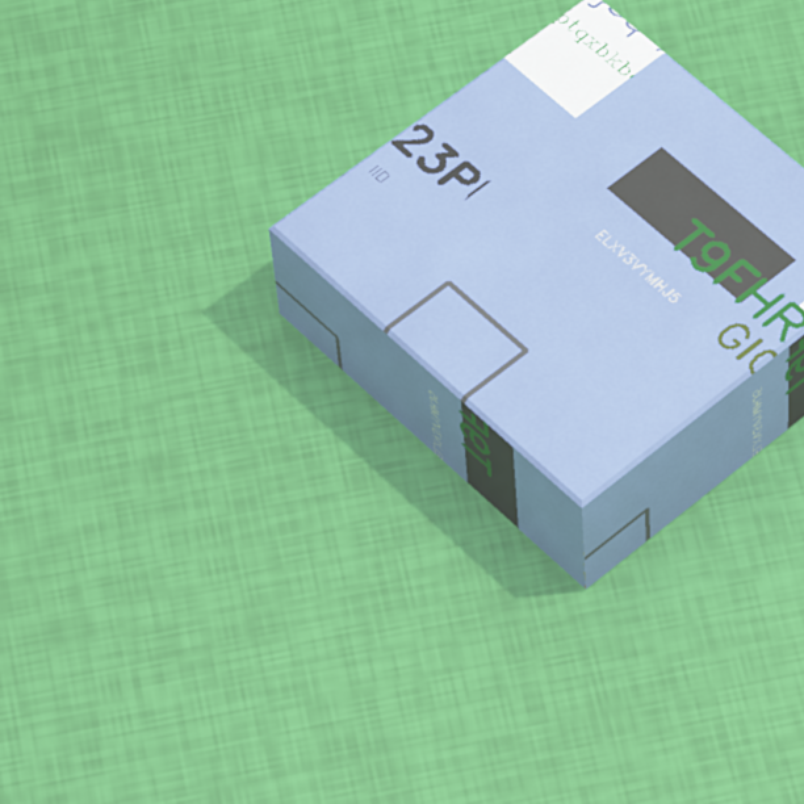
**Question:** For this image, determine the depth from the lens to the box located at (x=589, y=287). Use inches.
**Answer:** 37.1 in

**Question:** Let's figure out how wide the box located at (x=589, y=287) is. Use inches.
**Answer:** 3.6 in

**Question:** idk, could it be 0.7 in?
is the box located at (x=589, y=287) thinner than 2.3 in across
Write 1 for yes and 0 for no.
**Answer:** 0

